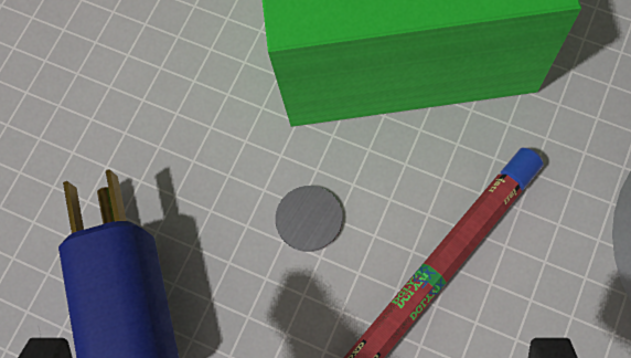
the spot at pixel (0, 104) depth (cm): 24
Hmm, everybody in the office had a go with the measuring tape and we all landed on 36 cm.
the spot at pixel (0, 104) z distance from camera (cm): 36
